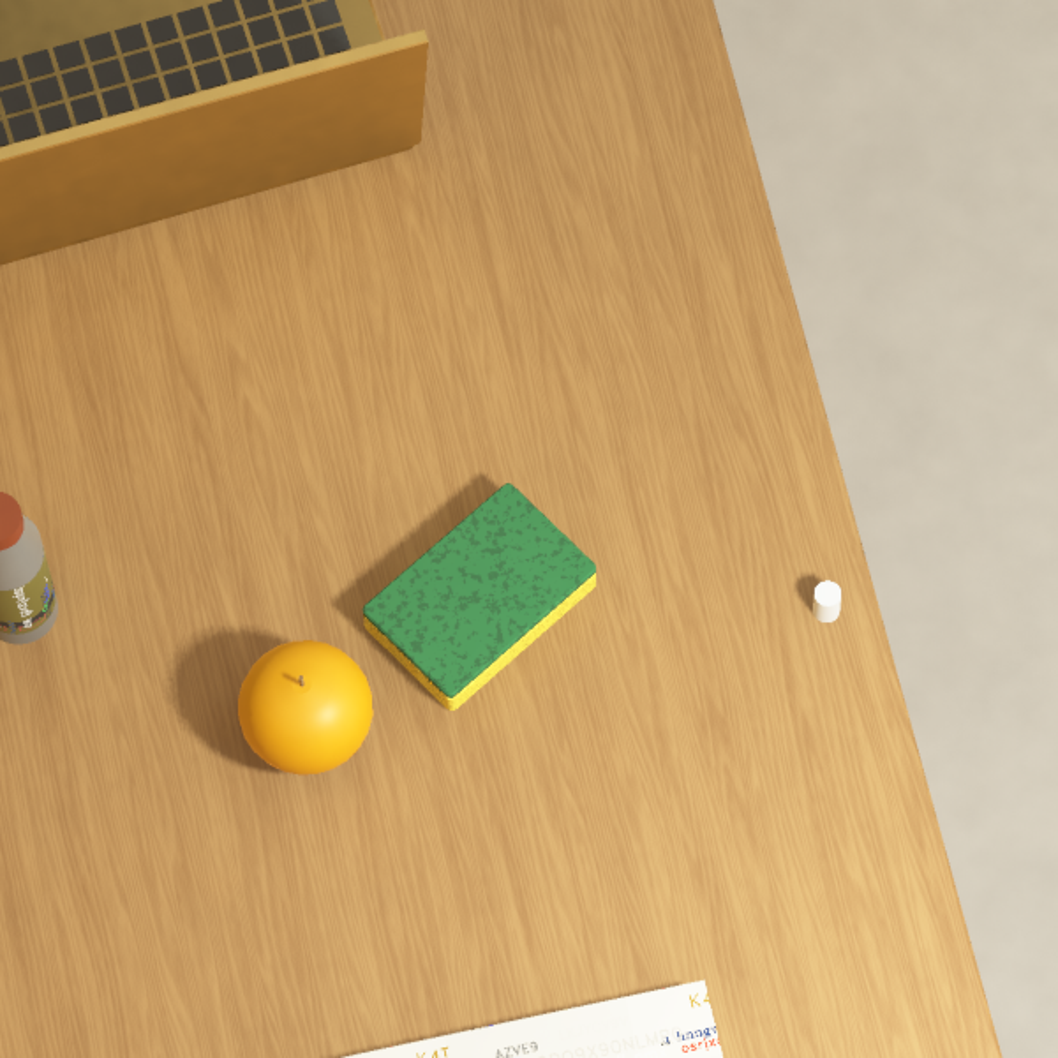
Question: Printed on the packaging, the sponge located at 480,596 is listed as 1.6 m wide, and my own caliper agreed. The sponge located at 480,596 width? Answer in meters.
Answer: It looks closer to 0.08 m, so I'd double-check that 1.6 m.

